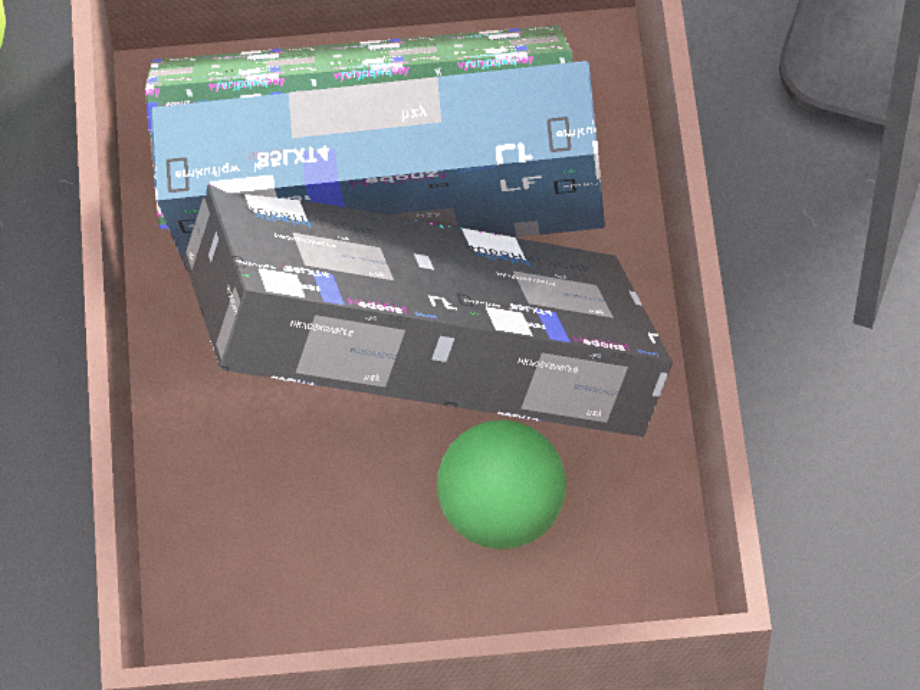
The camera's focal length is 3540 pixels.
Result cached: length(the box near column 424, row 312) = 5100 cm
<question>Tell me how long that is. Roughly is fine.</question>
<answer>About 20 cm, going by the photo. Is 5100 cm a typo?</answer>
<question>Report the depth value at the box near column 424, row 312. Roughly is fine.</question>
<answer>140 cm.</answer>
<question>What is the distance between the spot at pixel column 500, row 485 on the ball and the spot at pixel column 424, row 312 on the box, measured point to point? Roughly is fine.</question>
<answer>11 cm.</answer>
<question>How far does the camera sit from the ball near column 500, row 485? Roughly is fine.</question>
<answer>148 cm.</answer>
